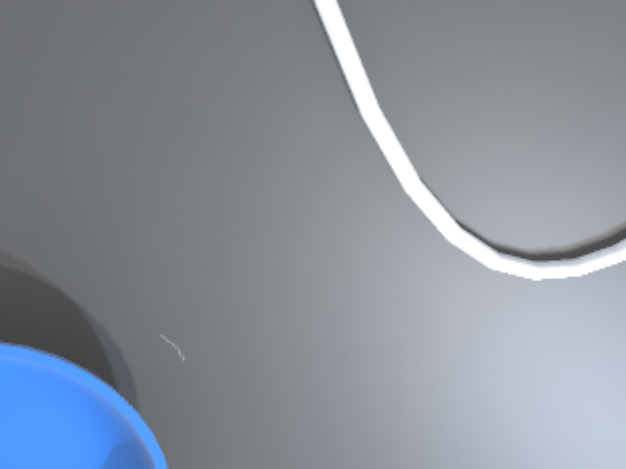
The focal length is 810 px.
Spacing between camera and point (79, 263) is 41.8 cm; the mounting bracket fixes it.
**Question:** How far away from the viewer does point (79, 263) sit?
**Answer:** 41.8 cm.

